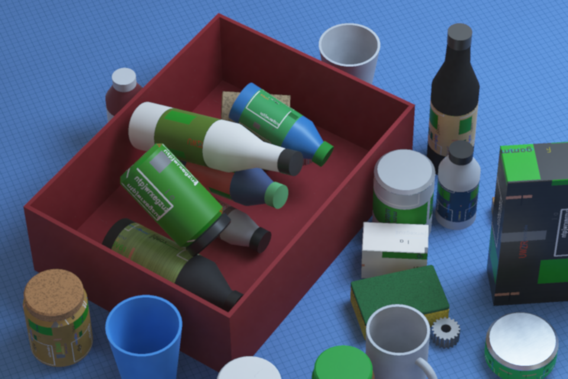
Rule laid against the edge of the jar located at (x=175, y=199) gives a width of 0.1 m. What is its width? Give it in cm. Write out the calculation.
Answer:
Real size ≈ 10.0 cm (your figure)
There's nothing to calculate: the width is 10.0 cm.
